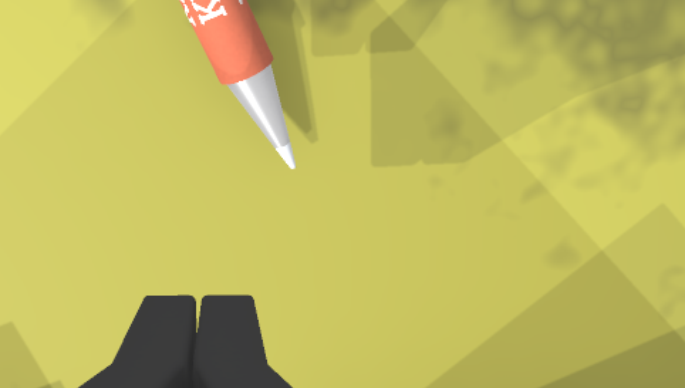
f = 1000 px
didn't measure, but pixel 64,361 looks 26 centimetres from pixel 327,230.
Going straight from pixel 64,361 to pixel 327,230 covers 6 centimetres.
